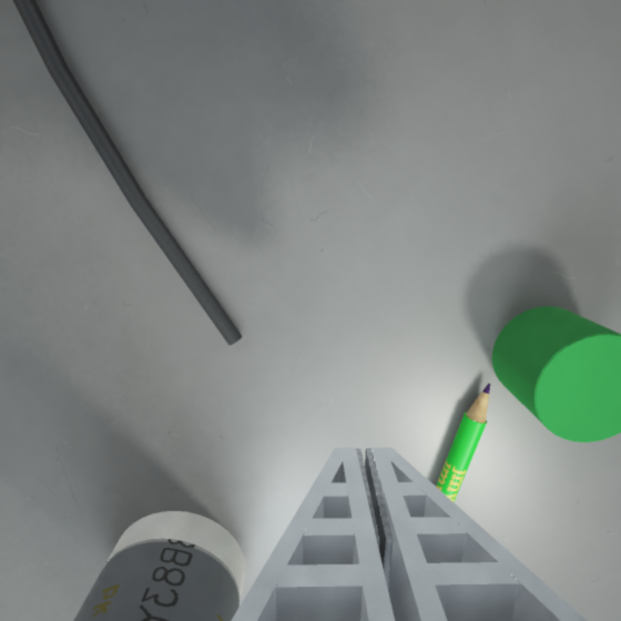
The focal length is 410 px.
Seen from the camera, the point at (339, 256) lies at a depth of 0.15 m.
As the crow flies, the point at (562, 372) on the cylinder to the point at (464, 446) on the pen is 0.05 m.
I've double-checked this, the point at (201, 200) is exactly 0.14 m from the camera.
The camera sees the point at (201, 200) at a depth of 0.14 m.
